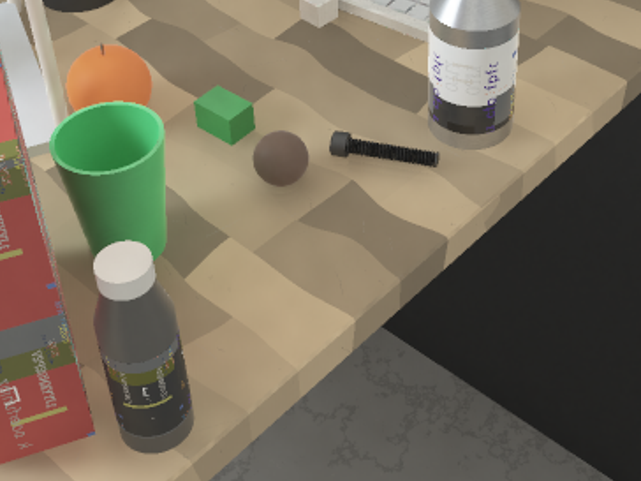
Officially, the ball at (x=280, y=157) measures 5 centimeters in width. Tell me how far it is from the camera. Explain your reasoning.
True span ~ 5.0 cm (as stated)
Edges: (254, 158), (307, 158)
Apparent span = 307 - 254 = 53 px
Focal length ~ 1190 px
Depth = focal length * true span / apparent span = 1190 * 5.0 / 53 = 112.3 cm
